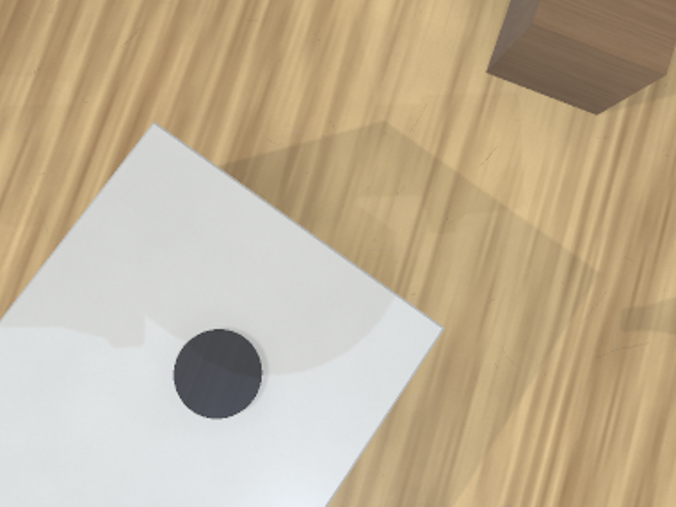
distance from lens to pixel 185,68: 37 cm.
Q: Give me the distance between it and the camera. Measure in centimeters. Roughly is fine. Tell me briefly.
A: No need to estimate: it's 37 cm.
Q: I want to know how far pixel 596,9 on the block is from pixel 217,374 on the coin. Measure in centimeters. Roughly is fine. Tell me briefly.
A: It comes to 24 cm.
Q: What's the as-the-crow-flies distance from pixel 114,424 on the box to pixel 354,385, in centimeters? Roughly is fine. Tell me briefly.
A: 9 cm
